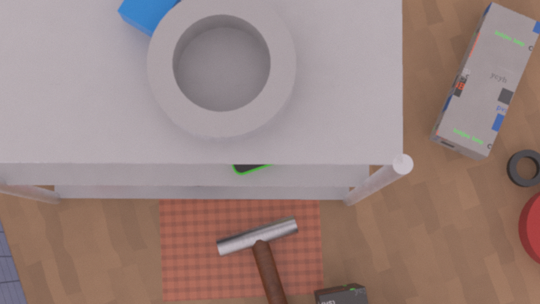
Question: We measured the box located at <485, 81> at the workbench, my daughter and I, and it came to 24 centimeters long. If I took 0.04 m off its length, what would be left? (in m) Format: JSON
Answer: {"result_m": 0.2}

